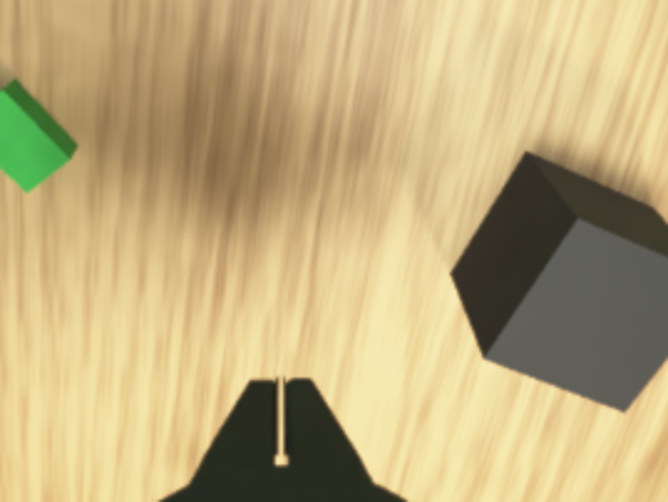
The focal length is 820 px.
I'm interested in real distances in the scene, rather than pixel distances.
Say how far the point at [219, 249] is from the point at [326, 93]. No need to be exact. 7 cm
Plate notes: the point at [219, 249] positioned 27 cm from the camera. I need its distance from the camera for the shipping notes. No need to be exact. 27 cm
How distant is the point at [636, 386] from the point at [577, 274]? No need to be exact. 4 cm
